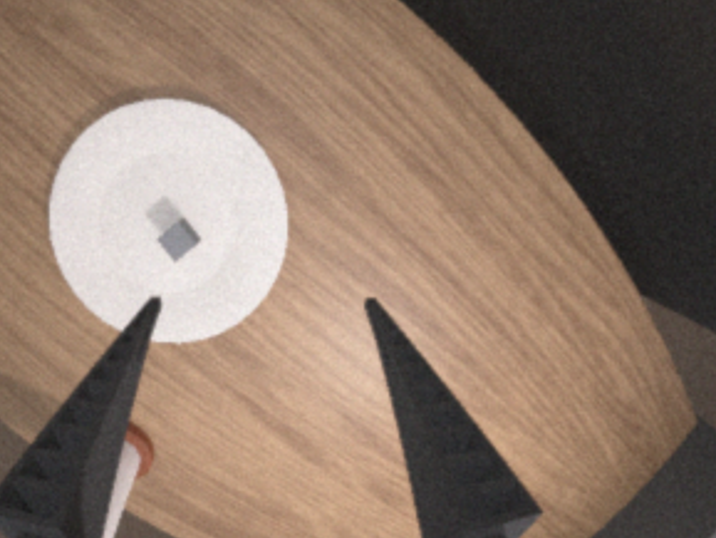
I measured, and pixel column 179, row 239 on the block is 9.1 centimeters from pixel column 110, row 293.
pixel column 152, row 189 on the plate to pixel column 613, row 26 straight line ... 48.8 centimeters
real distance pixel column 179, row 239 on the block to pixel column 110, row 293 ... 9.1 centimeters
